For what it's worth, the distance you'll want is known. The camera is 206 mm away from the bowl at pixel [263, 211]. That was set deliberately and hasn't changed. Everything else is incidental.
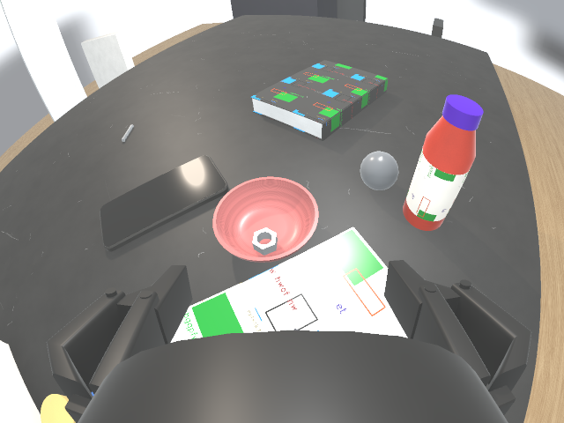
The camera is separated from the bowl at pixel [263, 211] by 206 mm.
